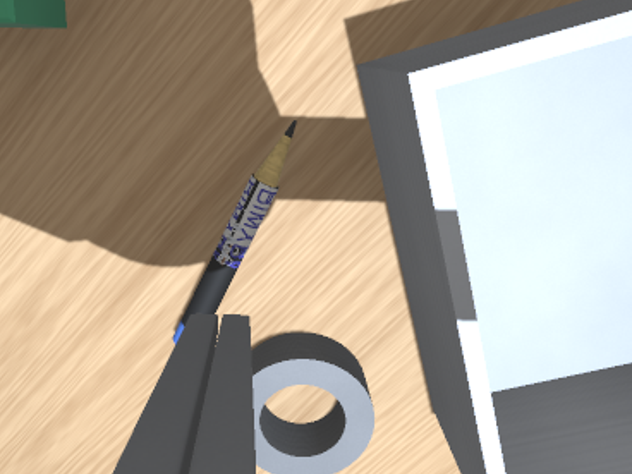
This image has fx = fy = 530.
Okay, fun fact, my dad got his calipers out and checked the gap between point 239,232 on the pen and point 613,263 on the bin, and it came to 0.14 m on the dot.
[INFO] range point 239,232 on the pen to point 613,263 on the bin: 0.14 m
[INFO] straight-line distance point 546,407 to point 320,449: 0.09 m
